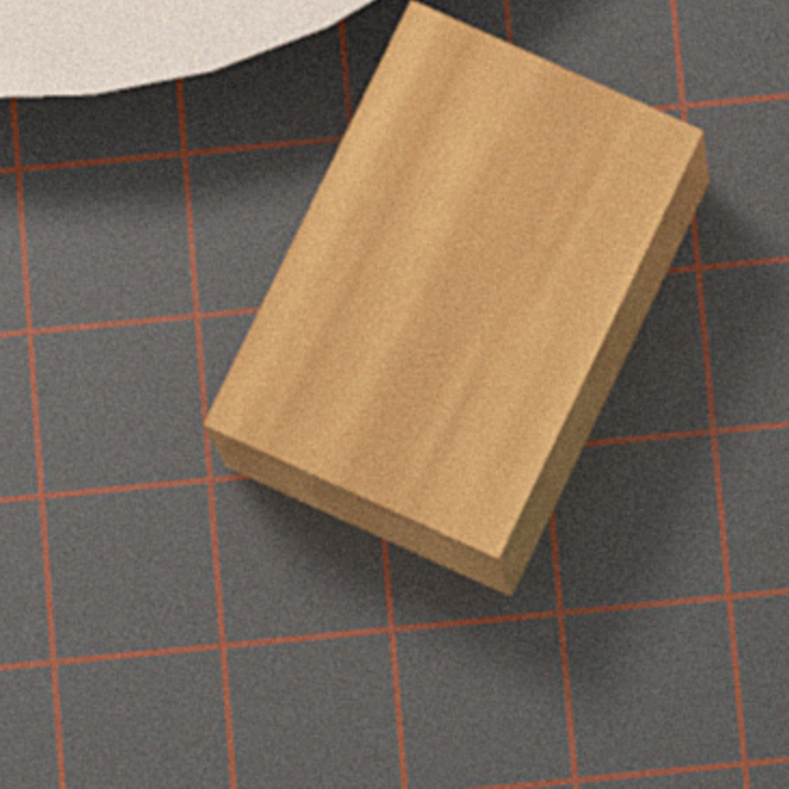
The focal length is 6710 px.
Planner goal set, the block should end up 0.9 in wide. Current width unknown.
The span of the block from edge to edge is 1.7 in.
